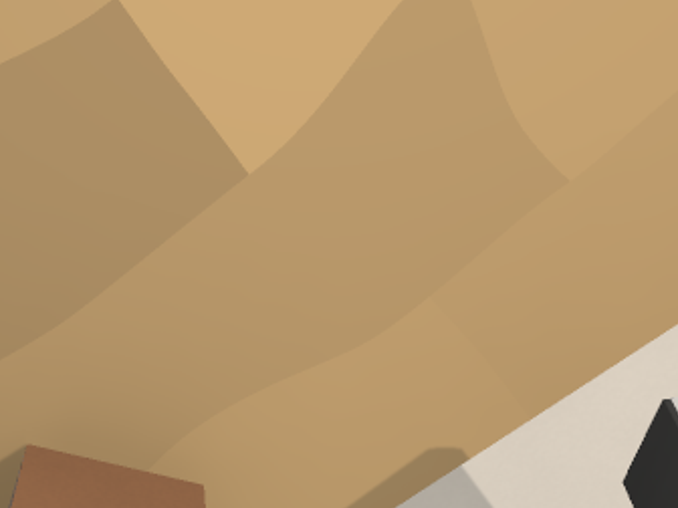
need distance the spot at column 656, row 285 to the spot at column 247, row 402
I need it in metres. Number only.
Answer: 0.057
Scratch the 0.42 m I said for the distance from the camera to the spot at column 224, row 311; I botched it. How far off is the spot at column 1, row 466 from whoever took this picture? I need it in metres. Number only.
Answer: 0.109
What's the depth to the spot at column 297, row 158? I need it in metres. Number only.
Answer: 0.101
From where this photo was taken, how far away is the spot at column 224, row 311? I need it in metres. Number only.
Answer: 0.107
